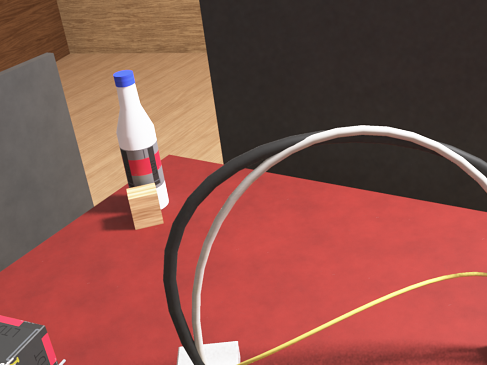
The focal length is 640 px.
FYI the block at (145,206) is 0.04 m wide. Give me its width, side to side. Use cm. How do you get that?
Actual size = 4.0 cm, as given
No estimate is needed, so the answer is 4.0 cm.
